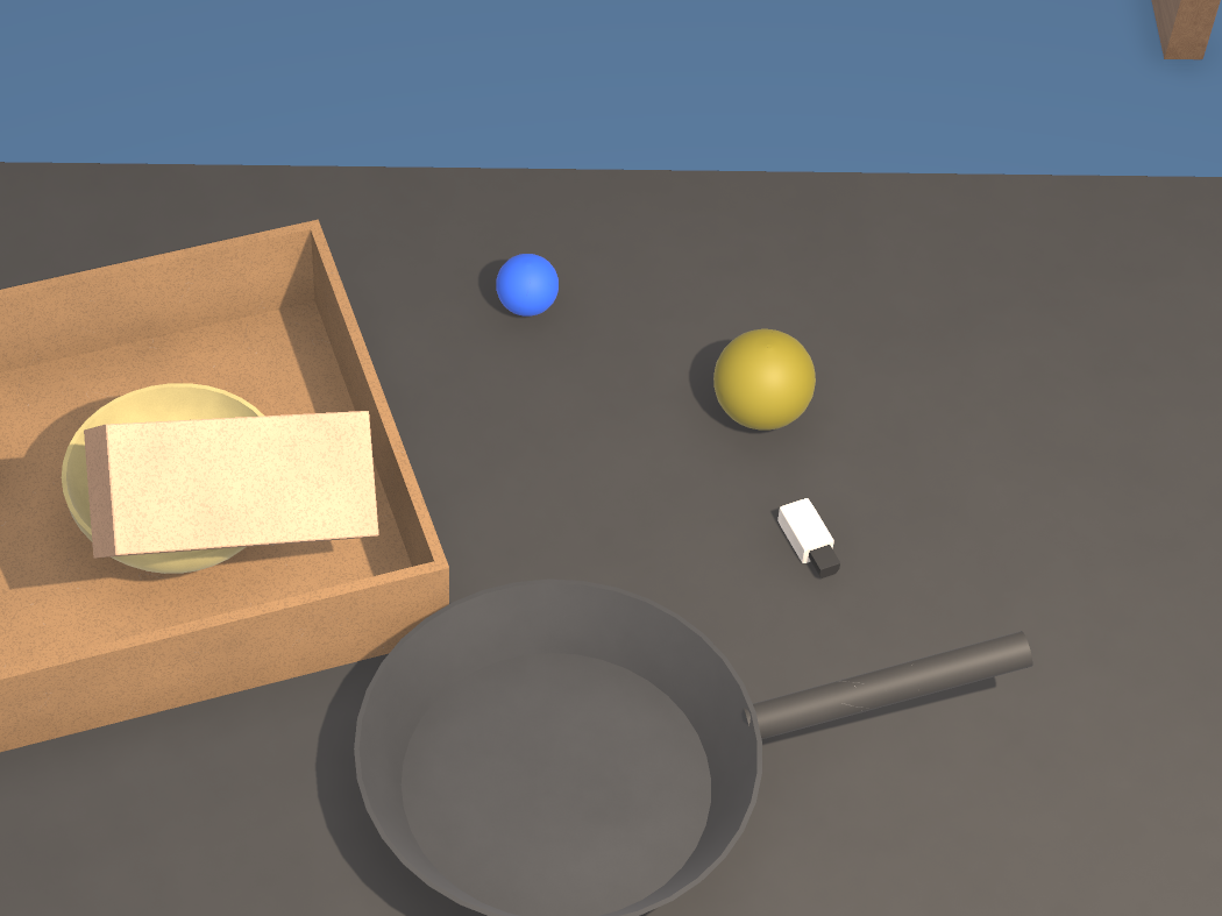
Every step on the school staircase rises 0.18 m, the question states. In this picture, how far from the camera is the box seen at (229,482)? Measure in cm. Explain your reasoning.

True span ≈ 17.6 cm
Endpoints: (88, 492), (372, 470)
Span in pixels = √((372 - 88)² + (492 - 470)²) = 285 px
Focal length ≈ 2680 px
Distance = focal length × true span / span in pixels = 2680 × 17.6 / 285 = 165.5 cm
